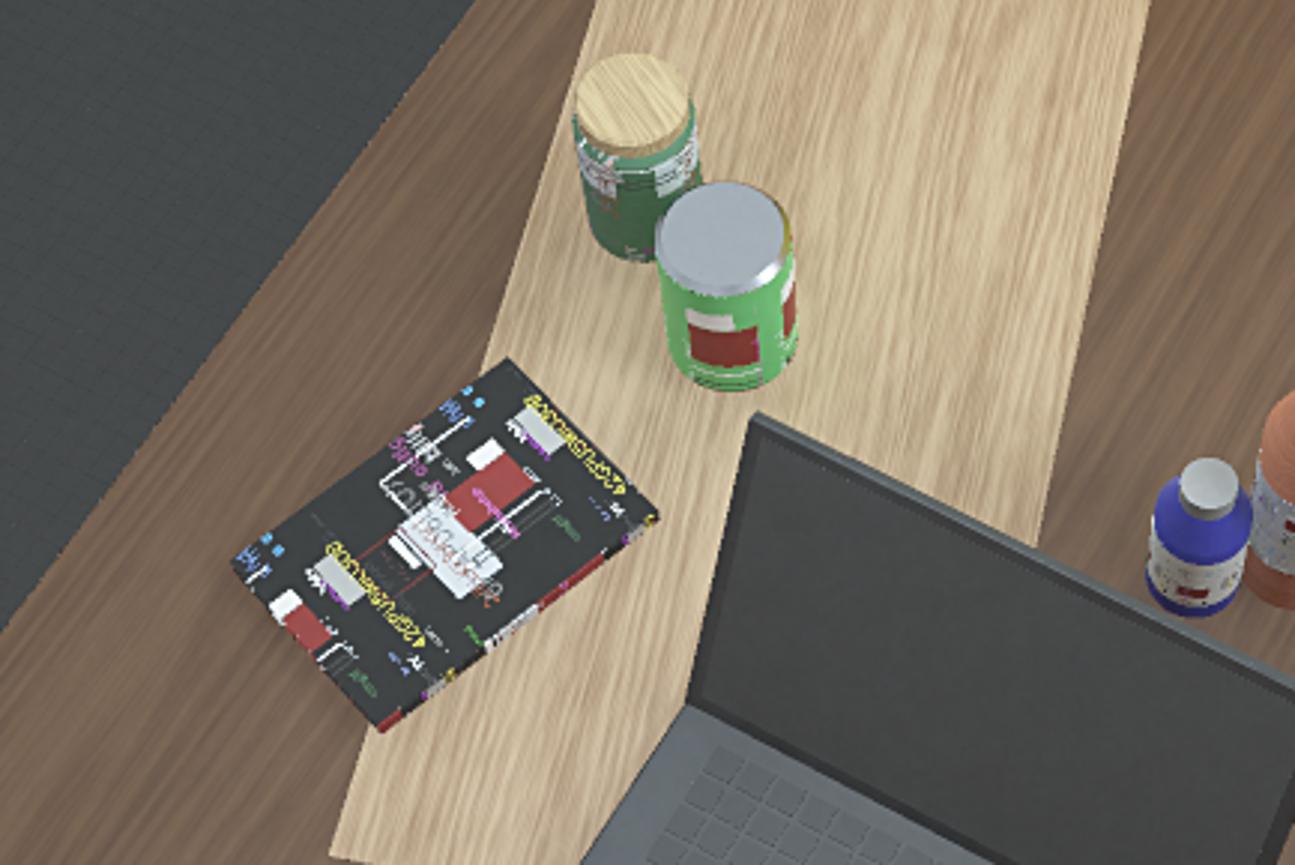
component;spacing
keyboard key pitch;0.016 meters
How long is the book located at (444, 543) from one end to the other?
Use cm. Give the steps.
Distance from the camera ≈ 167.2 cm
Endpoints: (305, 648), (582, 434)
Apparent span = √((582 - 305)² + (648 - 434)²) = 350 px
Focal length ≈ 3070 px
True span = distance from the camera · apparent span / focal length = 167.2 · 350 / 3070 = 19.1 cm
